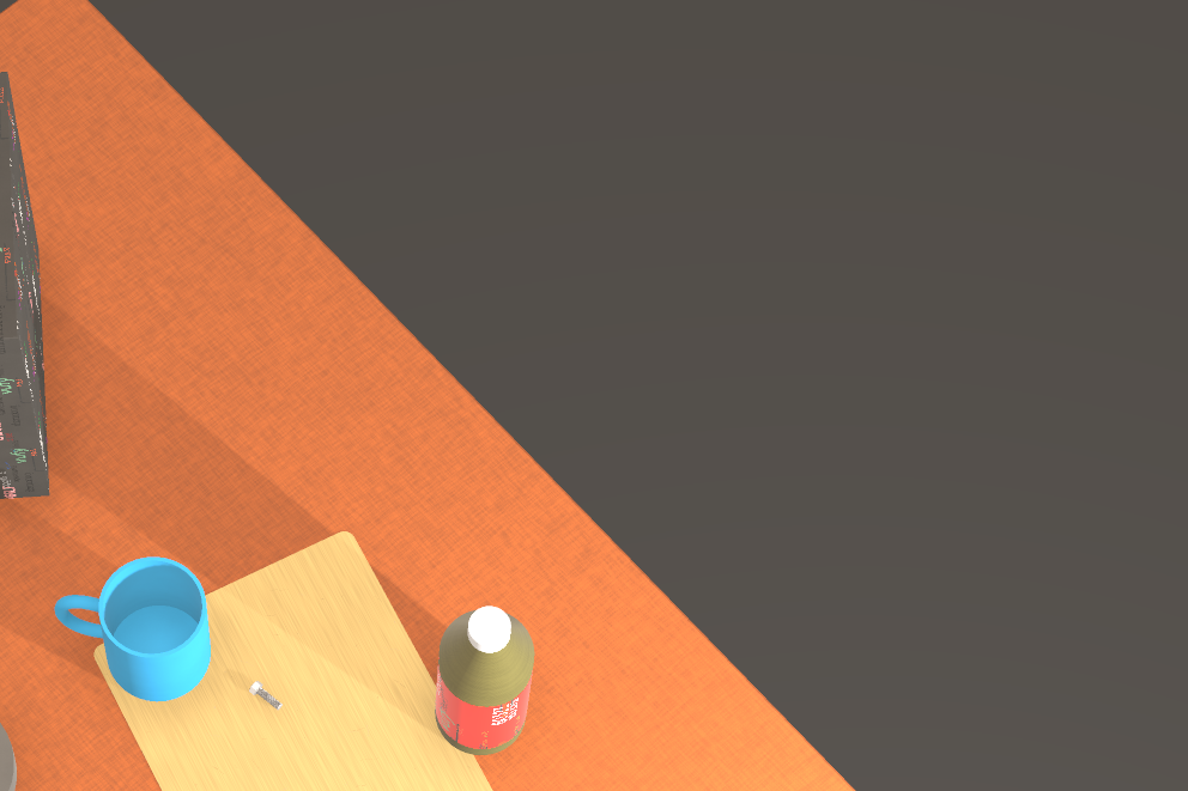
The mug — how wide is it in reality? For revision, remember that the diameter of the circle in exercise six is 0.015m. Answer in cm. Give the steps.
Depth ≈ 266.2 cm
Endpoints: (109, 578), (202, 678)
Span in pixels = √((202 − 109)² + (678 − 578)²) = 137 px
Focal length ≈ 3630 px
Real span = depth × span in pixels / focal length = 266.2 × 137 / 3630 = 10.0 cm
